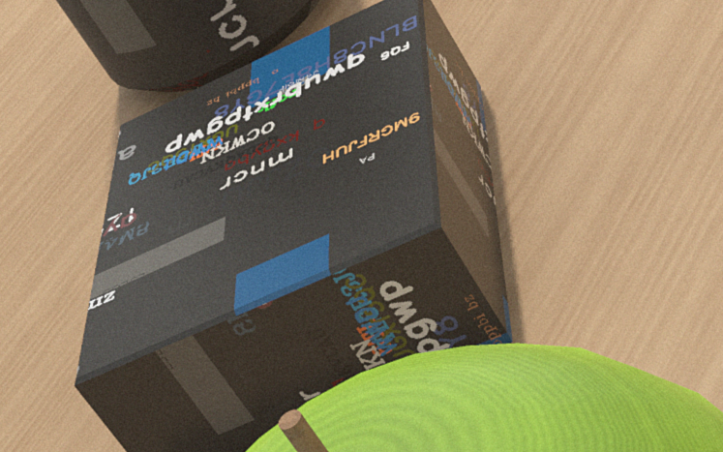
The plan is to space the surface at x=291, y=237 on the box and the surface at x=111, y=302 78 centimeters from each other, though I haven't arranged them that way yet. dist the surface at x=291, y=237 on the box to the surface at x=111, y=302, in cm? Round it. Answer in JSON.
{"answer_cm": 4}
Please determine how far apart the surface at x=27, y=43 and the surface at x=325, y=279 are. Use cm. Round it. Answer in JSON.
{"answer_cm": 24}
